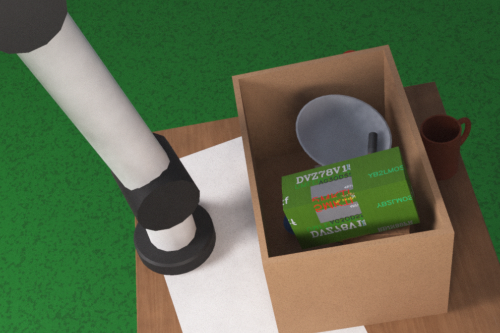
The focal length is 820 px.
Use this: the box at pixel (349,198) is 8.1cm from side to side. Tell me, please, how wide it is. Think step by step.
True span = 8.1 cm (given)
No estimate is needed, so the answer is 8.1 cm.
